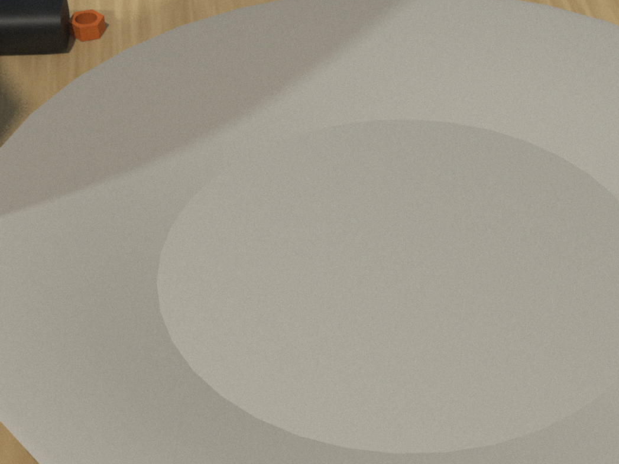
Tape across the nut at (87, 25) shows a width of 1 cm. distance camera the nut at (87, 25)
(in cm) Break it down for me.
Physical size ≈ 1.0 cm (your figure)
Edges: (69, 28), (104, 22)
Apparent size = √((104 - 69)² + (28 - 22)²) = 36 px
Focal length ≈ 1410 px
Distance from the camera = focal length · physical size / apparent size = 1410 · 1.0 / 36 = 39.2 cm
